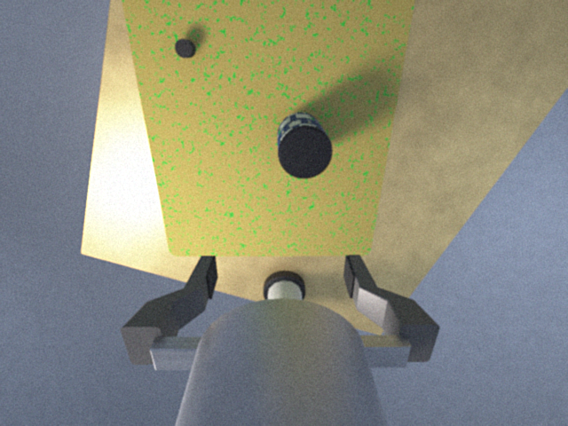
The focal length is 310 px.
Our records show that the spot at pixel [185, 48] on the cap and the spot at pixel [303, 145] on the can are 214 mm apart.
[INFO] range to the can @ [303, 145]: 403 mm
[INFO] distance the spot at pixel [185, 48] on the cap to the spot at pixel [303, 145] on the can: 214 mm
